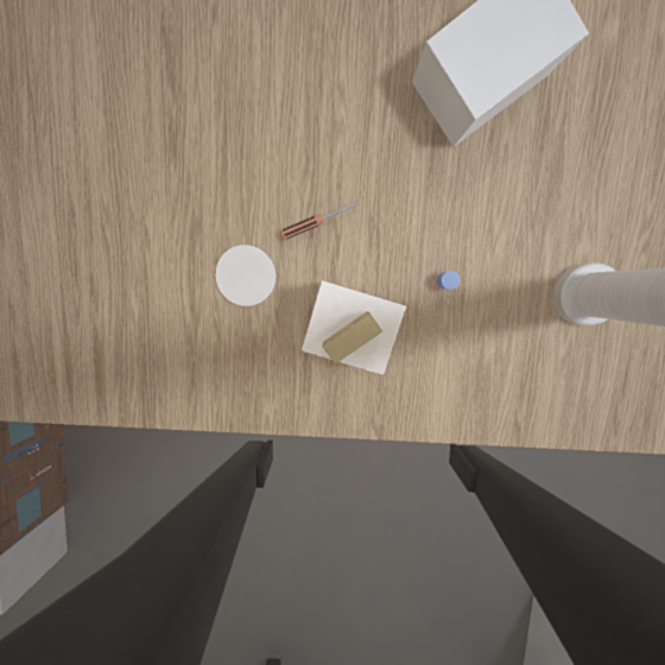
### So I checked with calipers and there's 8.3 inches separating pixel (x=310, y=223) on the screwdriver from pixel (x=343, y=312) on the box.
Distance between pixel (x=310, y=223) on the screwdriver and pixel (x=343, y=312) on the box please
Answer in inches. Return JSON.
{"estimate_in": 8.3}

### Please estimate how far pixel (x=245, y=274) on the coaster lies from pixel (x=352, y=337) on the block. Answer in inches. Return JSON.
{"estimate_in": 11.7}

